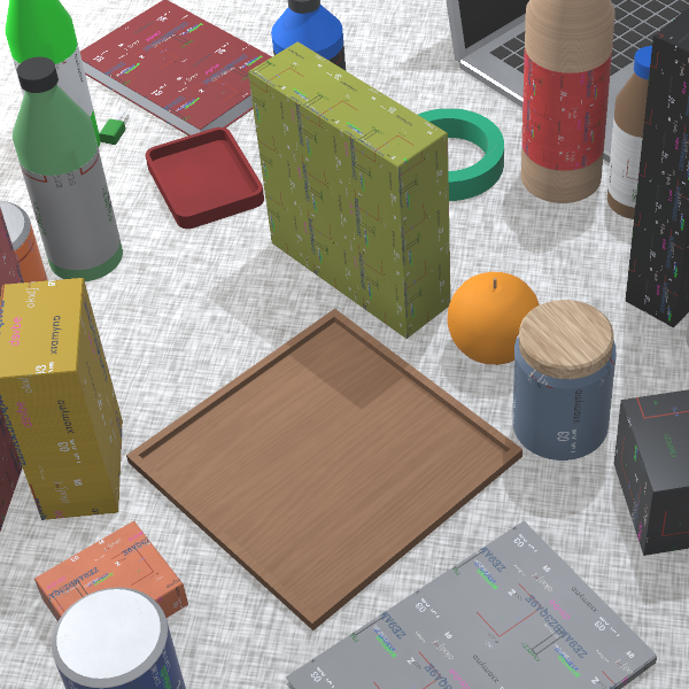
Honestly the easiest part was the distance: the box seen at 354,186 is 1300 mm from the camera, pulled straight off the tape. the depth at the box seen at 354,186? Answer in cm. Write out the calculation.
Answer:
Depth = 130.0 cm (given)
No estimate is needed, so the answer is 130.0 cm.
